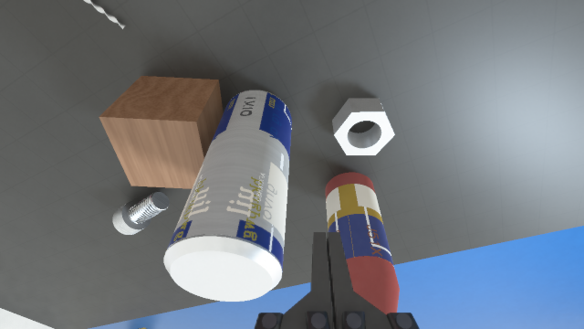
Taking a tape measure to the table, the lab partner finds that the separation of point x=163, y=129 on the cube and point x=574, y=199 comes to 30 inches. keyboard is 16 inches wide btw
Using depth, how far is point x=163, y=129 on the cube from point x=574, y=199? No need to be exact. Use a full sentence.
The segment joining point x=163, y=129 on the cube and point x=574, y=199 has a length of 30 inches.
